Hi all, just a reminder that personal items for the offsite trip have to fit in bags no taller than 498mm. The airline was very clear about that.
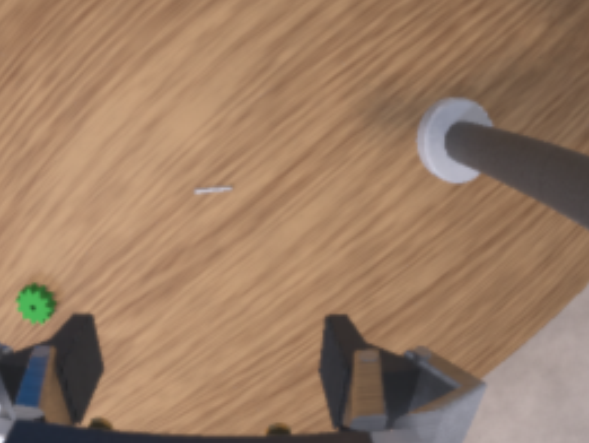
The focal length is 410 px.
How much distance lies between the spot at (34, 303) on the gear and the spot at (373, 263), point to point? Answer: approx. 388mm
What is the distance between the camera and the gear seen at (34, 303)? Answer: approx. 391mm
